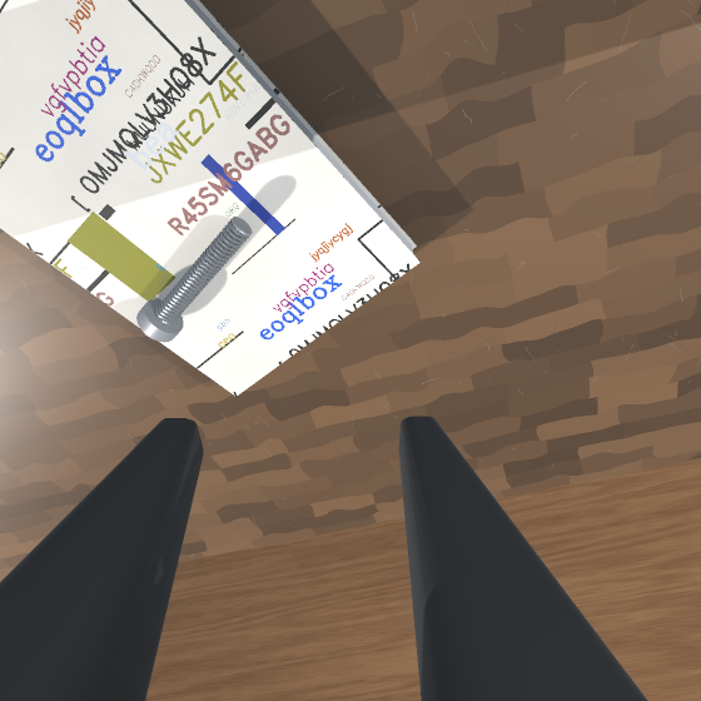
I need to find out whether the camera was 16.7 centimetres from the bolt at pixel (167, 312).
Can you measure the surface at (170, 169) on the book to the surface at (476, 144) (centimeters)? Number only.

12.2

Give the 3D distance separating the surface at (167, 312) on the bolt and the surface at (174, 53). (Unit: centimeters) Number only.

10

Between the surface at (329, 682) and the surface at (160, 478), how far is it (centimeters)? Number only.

55.9

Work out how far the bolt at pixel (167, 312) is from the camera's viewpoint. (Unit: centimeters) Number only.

23

